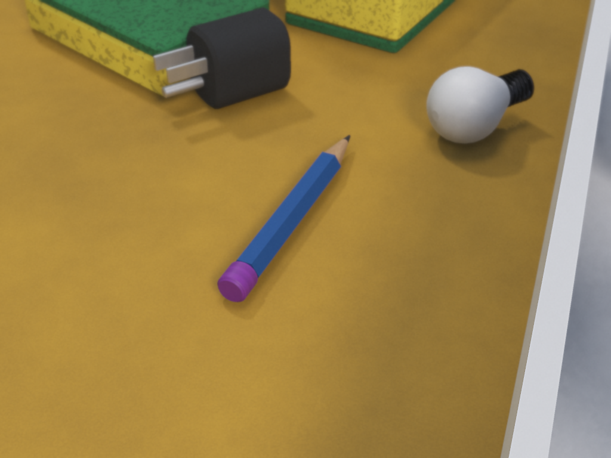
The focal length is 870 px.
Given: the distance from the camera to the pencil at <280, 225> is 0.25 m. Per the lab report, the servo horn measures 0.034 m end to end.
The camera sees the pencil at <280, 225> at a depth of 0.25 m.
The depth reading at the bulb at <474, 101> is 0.28 m.
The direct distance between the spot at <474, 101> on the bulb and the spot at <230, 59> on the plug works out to 0.084 m.
